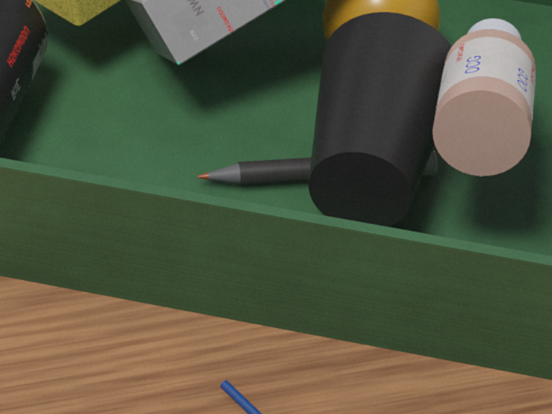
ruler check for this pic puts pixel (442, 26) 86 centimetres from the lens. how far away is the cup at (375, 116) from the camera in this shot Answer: 71.7 centimetres.
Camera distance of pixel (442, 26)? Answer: 86 centimetres.
